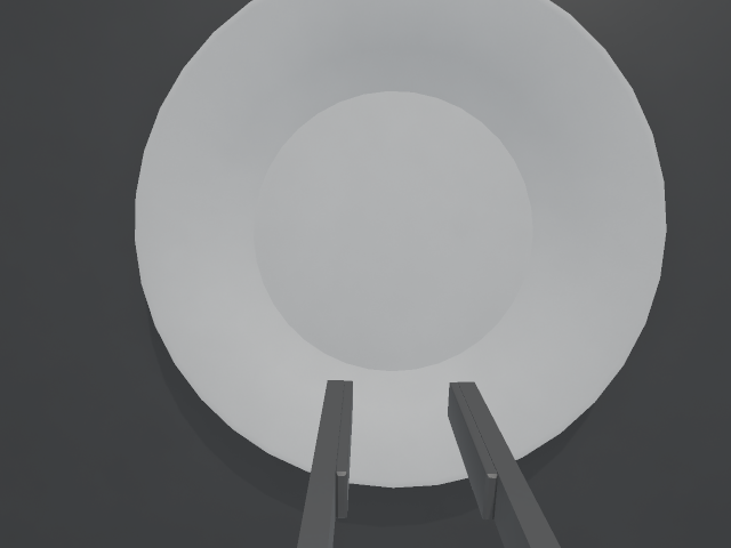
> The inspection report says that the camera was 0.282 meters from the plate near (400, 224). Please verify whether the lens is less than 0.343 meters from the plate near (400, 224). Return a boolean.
true
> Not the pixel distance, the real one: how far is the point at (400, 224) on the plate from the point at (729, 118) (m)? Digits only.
0.202
